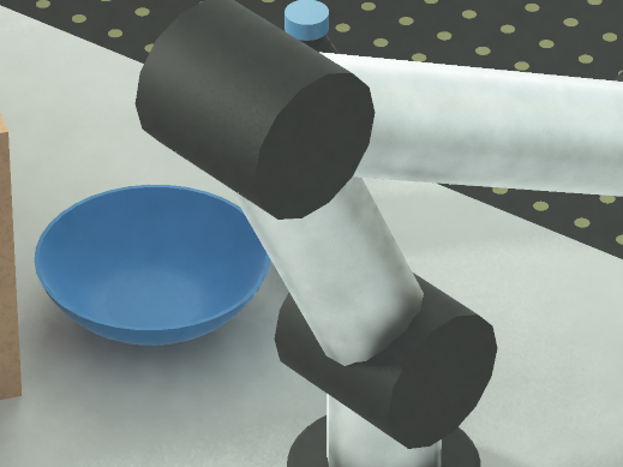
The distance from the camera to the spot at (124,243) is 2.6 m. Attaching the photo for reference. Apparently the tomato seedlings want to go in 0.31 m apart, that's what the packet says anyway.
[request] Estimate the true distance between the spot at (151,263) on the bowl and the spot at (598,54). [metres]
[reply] 1.55 m.
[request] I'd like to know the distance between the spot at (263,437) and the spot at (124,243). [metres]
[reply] 0.18 m.
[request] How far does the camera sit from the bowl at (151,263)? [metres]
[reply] 2.6 m.
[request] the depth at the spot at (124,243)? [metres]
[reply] 2.6 m.
